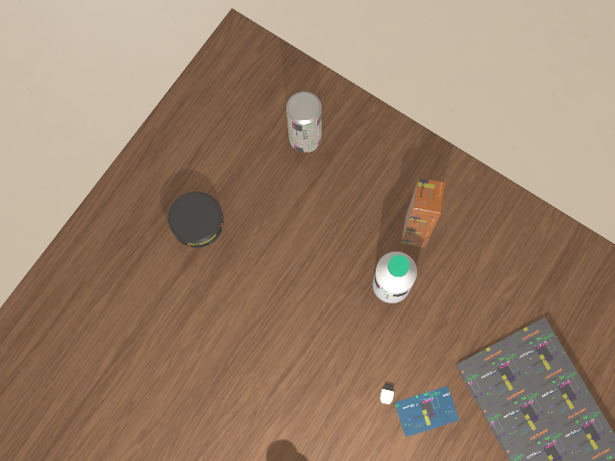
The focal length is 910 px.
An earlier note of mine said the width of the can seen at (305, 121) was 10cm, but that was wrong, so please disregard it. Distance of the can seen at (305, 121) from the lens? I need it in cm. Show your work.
Physical size ≈ 5.1 cm
Edge pixels: (287, 121), (321, 121)
Apparent size = 321 − 287 = 34 px
Depth = focal length × physical size ÷ apparent size = 910 × 5.1 ÷ 34 = 136.5 cm
